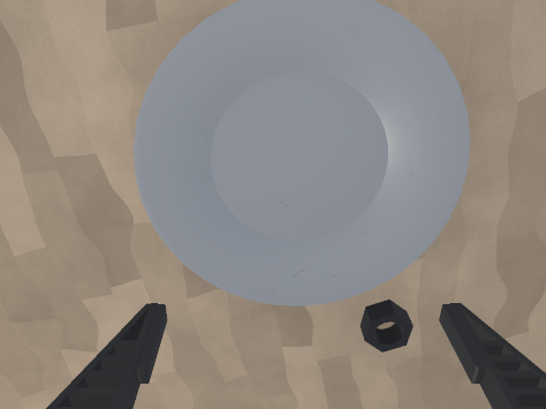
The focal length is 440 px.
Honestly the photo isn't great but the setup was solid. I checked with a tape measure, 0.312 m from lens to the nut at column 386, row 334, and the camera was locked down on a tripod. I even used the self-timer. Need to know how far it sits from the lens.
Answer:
0.312 m
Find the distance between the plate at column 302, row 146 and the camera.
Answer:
About 0.254 m
